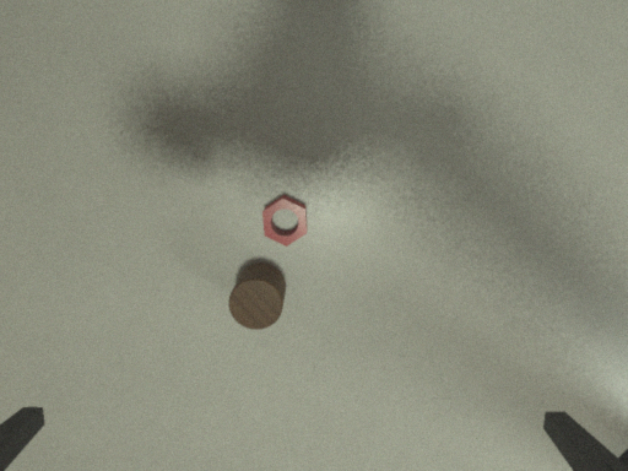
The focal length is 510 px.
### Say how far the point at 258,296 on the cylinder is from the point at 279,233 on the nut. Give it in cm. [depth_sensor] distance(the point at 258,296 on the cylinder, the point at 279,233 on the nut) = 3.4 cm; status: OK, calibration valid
3.4

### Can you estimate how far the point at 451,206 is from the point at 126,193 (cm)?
16.8

